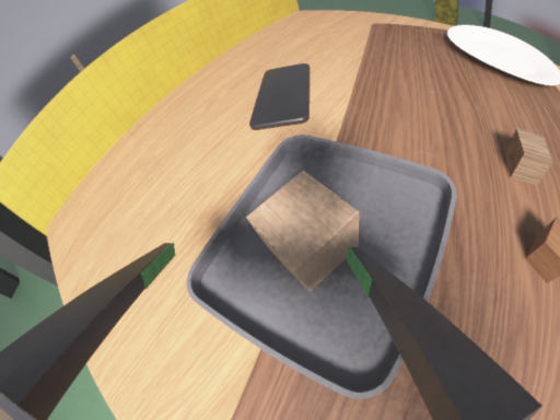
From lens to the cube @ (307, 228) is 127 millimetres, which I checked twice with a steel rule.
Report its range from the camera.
127 millimetres

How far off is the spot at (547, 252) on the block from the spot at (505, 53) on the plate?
369 millimetres

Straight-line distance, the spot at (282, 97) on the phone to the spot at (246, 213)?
151 millimetres

